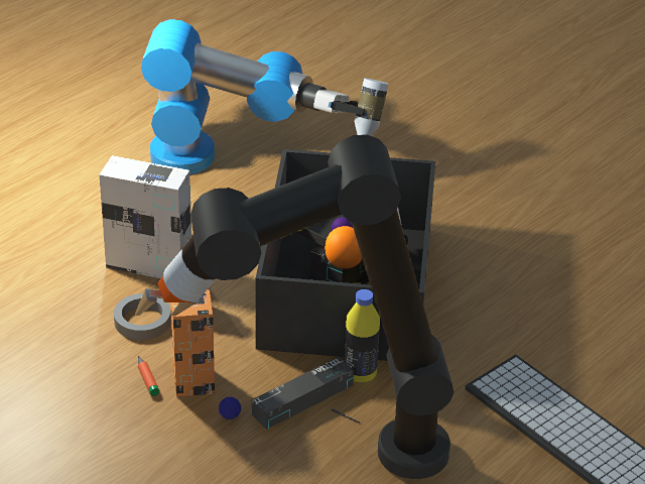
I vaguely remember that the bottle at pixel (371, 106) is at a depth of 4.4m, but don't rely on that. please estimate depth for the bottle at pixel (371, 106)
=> The bottle at pixel (371, 106) sits 3.43m from the camera.
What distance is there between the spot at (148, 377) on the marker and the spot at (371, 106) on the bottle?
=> As the crow flies, the spot at (148, 377) on the marker to the spot at (371, 106) on the bottle is 0.77m.
